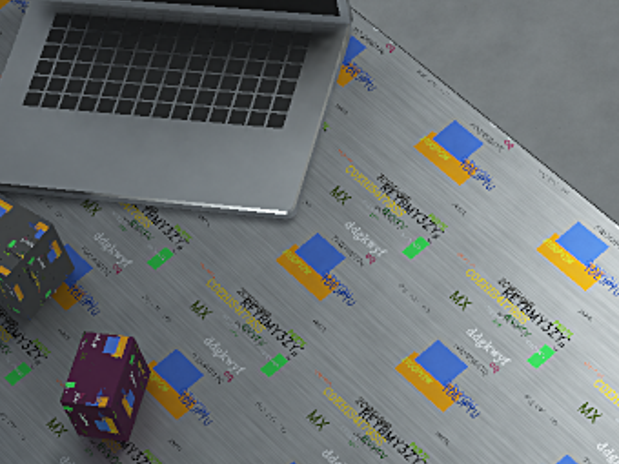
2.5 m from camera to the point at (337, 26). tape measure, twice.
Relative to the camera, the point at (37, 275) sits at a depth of 2.39 m.
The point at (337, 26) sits 2.5 m from the camera.
